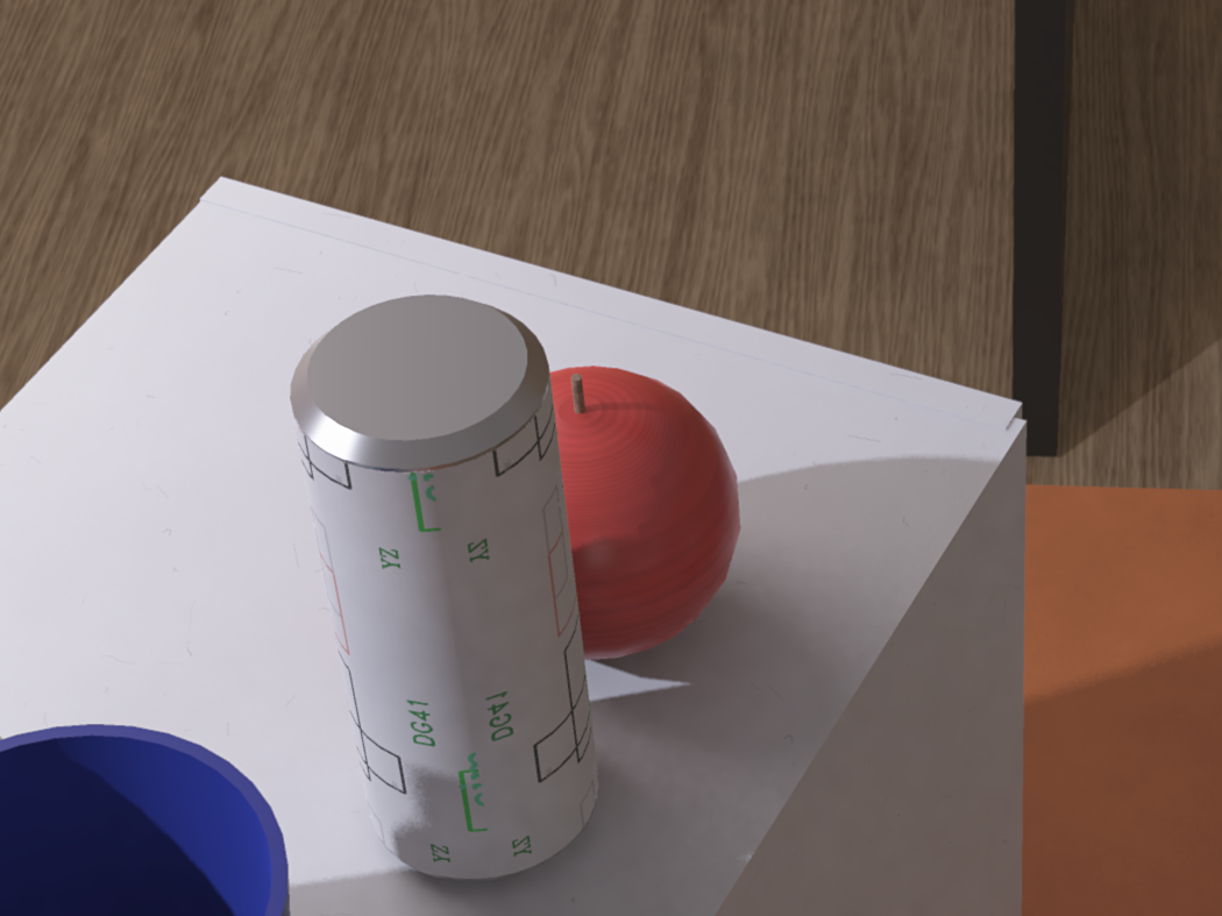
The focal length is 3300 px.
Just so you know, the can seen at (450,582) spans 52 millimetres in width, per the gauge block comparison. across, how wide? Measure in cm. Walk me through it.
Real size = 5.2 cm (as stated)
There's nothing to calculate: the width is 5.2 cm.
